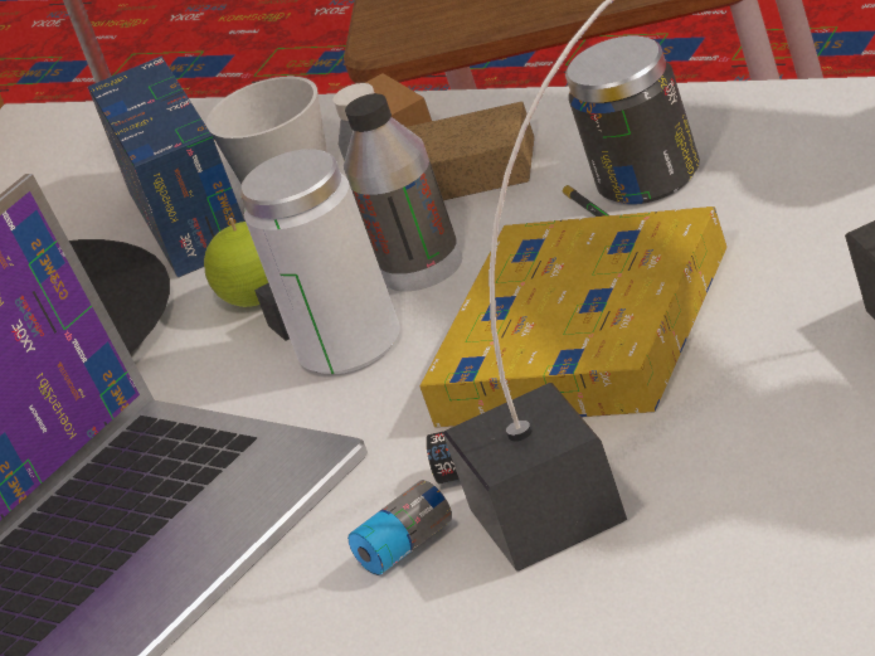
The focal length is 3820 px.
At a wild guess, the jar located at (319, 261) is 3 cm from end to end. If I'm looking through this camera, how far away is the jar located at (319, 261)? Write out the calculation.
Real size ≈ 15.6 cm
Edge pixels: (280, 154), (357, 367)
Apparent size = √((357 - 280)² + (367 - 154)²) = 226 px
Depth = focal length · real size / apparent size = 3820 · 15.6 / 226 = 263.7 cm
